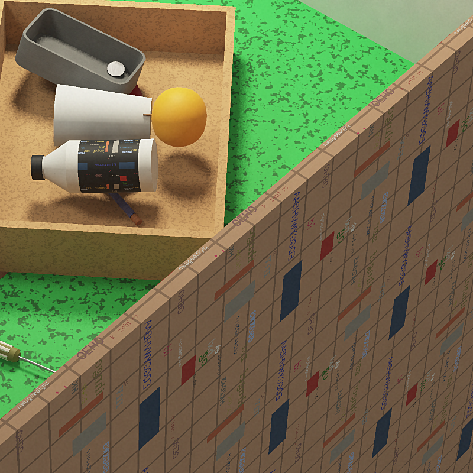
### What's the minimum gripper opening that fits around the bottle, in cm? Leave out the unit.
6

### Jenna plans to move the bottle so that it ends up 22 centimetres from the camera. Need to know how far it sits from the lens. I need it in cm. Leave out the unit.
256

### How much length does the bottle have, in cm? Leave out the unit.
15

